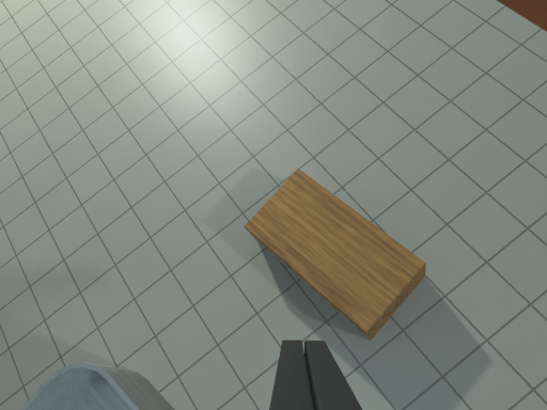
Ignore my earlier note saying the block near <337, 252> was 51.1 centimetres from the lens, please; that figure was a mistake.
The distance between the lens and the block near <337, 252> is 26.5 centimetres.
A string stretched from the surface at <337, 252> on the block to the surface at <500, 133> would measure 12.9 centimetres.
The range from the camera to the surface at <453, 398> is 24.8 centimetres.
